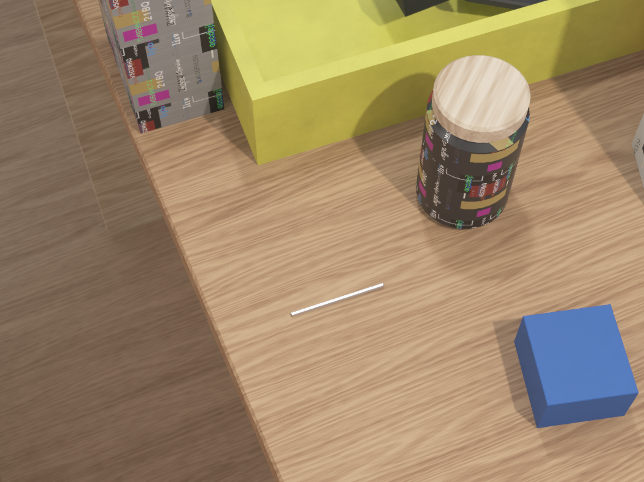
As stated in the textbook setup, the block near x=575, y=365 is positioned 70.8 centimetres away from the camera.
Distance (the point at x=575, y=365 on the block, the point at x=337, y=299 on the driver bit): 16.7 centimetres.
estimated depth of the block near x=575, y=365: 70.8 centimetres.
